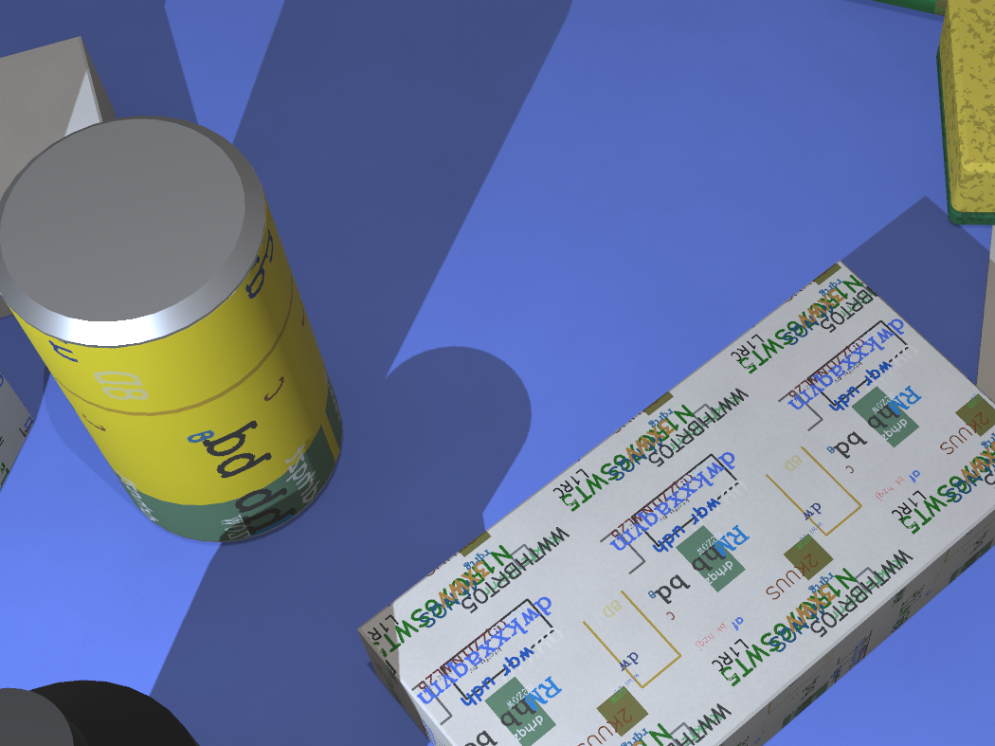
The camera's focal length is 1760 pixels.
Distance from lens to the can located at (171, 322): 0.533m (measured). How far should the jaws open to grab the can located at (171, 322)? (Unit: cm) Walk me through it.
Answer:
Distance ≈ 53.3 cm (as stated)
Endpoints: (67, 397), (286, 258)
Span in the image = √((286 - 67)² + (397 - 258)²) = 259 px
Actual span = distance × span in the image / focal length = 53.3 × 259 / 1760 = 7.8 cm
